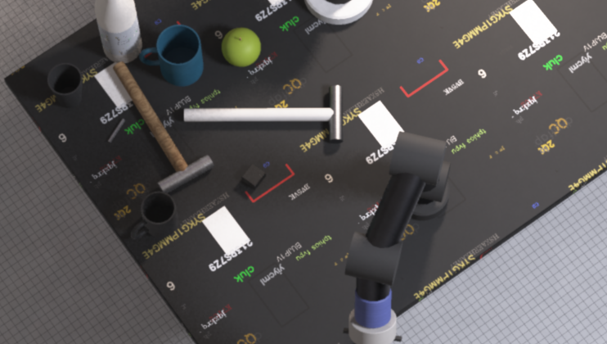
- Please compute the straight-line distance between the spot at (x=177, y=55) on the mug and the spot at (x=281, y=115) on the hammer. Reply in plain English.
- Around 0.24 m, point to point.
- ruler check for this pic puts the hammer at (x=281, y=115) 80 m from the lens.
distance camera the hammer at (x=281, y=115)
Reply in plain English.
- About 4.62 m, going by the photo. Is 80 m a typo?
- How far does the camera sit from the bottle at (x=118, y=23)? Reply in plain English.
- 4.5 m.
